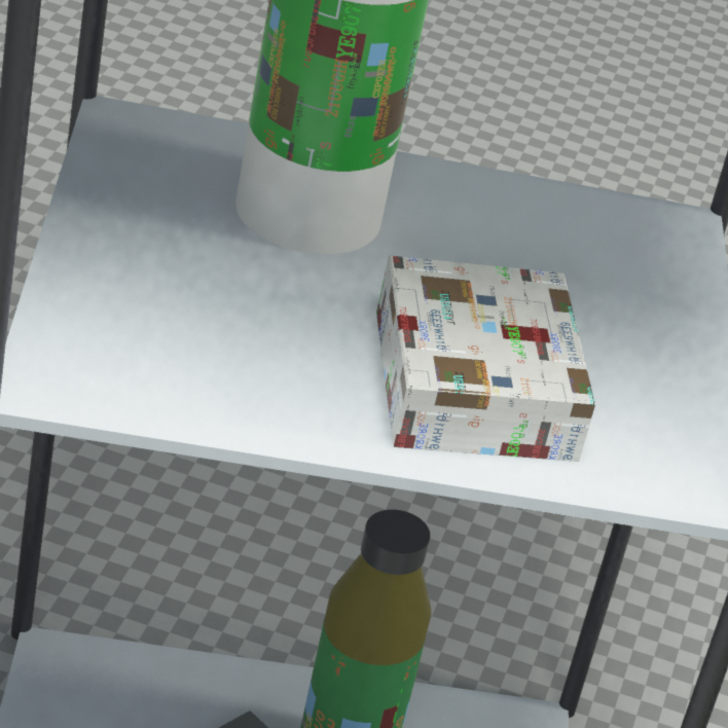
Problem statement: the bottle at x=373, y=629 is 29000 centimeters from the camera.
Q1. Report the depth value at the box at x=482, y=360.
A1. Approximately 84 centimeters.

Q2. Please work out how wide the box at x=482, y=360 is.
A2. Approximately 7.7 centimeters.

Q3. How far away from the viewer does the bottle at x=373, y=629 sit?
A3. I think there's been a mix-up: it looks like 104.7 centimeters, not 29000 centimeters.

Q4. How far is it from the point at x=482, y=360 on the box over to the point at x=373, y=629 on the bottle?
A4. Approximately 25.2 centimeters.

